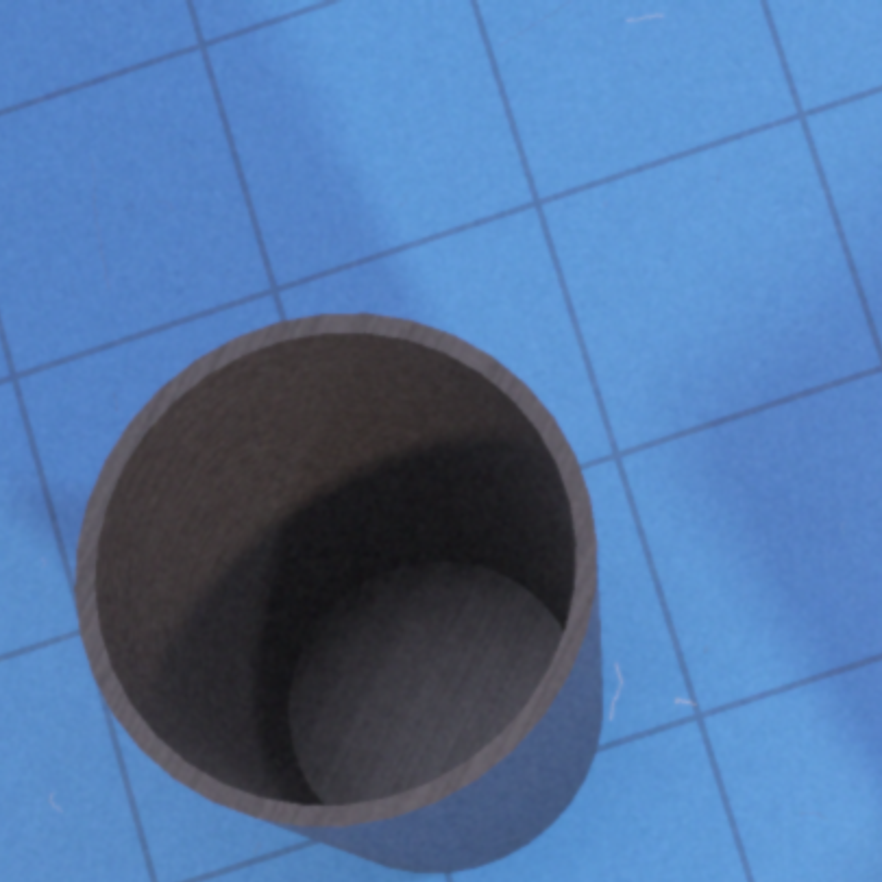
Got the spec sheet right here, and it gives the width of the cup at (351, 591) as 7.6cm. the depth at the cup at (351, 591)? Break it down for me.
Physical span = 7.6 cm (your figure)
Endpoints: (75, 593), (597, 593)
Span in the image = 597 − 75 = 522 px
Focal length ≈ 5110 px
Depth = focal length × physical span / span in the image = 5110 × 7.6 / 522 = 74.4 cm
